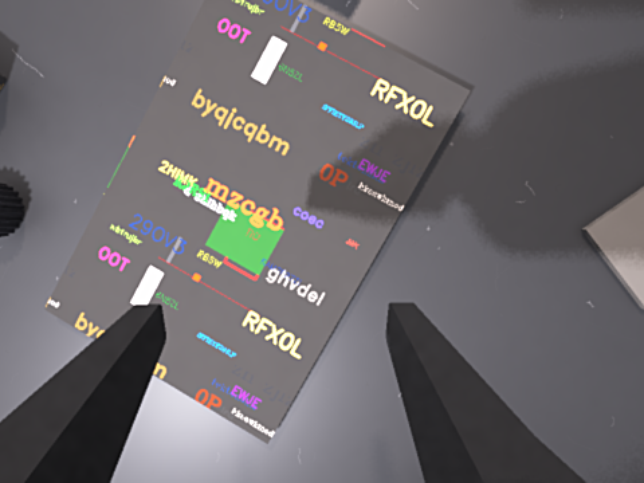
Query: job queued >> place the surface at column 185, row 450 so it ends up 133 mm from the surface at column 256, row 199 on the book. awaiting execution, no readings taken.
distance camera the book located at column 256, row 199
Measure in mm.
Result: It's about 197 mm away.
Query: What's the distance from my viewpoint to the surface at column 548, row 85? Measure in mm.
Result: The depth is 201 mm.
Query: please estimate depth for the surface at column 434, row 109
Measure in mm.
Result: Close to 193 mm.
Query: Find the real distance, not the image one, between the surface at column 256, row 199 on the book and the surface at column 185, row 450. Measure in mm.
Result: Looks like 140 mm.
